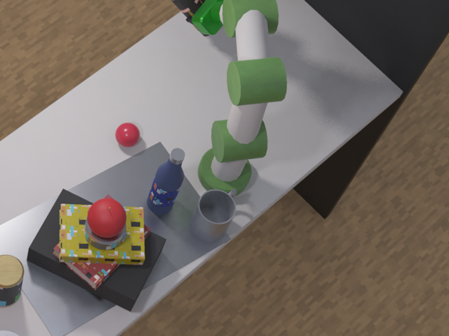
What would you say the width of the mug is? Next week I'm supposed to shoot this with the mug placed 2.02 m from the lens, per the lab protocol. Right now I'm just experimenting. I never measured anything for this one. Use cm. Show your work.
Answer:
Depth ≈ 279.1 cm
Edge pixels: (197, 205), (231, 220)
Size in the image = √((231 - 197)² + (220 - 205)²) = 37 px
Focal length ≈ 1250 px
Real size = depth · size in the image / focal length = 279.1 · 37 / 1250 = 8.3 cm
